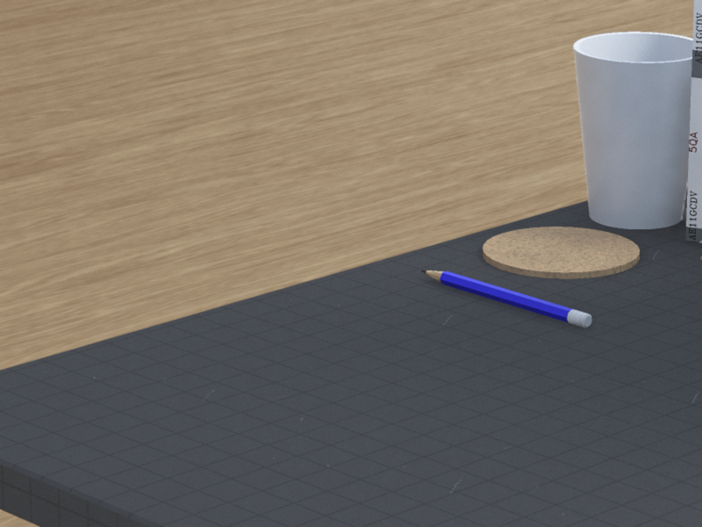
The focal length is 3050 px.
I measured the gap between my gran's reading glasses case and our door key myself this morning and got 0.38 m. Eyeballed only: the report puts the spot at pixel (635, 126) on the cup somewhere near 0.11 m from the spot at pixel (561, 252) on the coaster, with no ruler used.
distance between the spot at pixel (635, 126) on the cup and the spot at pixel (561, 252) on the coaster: 0.1 m
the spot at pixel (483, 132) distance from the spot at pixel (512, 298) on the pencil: 3.89 m
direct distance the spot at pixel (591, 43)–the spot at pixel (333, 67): 4.2 m
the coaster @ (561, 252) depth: 1.9 m
